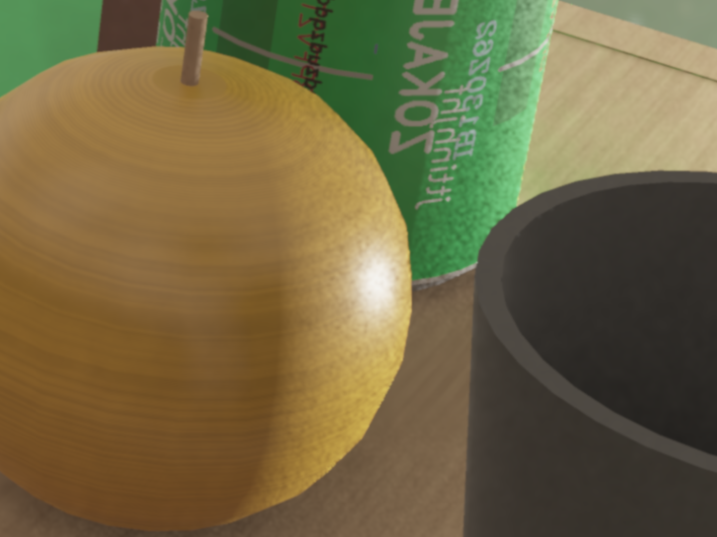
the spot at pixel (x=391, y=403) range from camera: 17.3 inches
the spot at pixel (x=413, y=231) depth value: 18.1 inches
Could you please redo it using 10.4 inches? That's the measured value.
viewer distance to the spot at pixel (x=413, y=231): 10.4 inches
